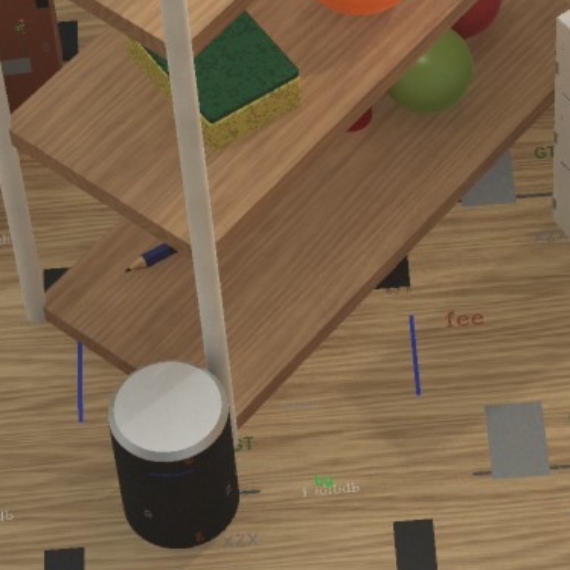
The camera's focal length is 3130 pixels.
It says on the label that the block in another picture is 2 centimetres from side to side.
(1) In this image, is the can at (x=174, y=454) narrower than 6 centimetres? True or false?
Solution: false
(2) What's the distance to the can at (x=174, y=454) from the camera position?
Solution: 189 centimetres
